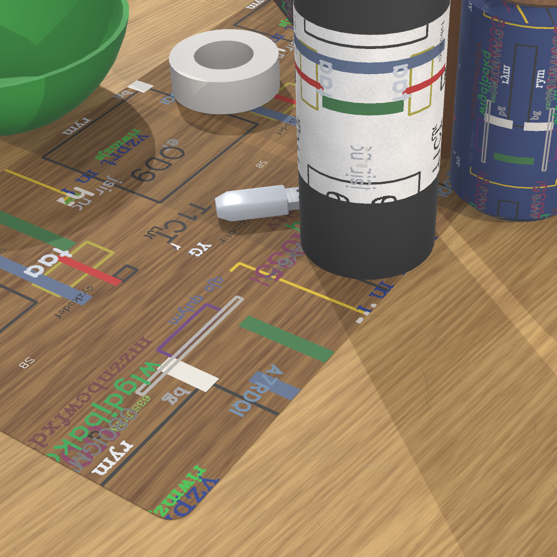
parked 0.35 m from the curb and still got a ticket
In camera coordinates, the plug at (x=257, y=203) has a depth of 0.512 m.
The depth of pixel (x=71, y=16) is 0.626 m.
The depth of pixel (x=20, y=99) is 0.532 m.
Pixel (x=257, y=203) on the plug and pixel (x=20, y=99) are 0.124 m apart.
